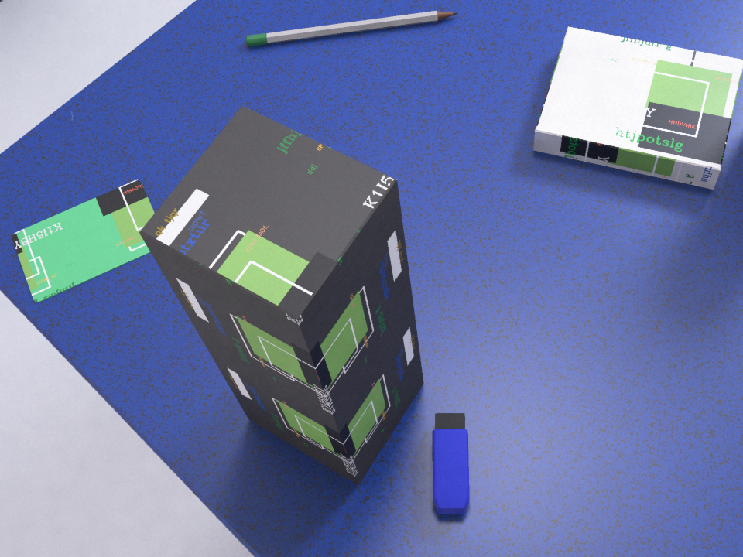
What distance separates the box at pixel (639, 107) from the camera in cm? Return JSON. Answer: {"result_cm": 60.9}
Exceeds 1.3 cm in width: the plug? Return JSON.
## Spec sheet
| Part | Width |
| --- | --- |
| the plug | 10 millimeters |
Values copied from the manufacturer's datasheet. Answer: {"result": false}
